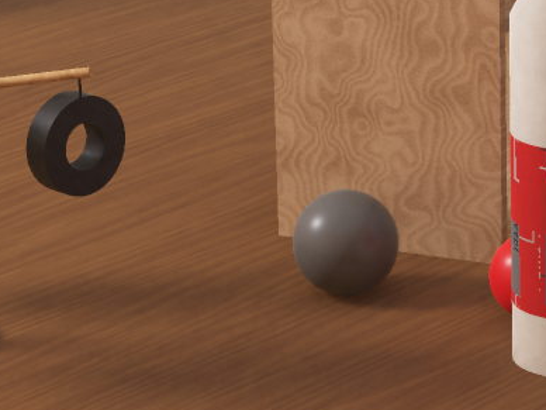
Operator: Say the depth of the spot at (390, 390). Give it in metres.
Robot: 2.09 meters.
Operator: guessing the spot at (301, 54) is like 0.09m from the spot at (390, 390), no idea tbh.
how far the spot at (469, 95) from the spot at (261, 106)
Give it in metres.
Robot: 0.46 meters.
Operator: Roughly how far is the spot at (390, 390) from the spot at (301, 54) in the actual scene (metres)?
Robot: 0.35 meters.
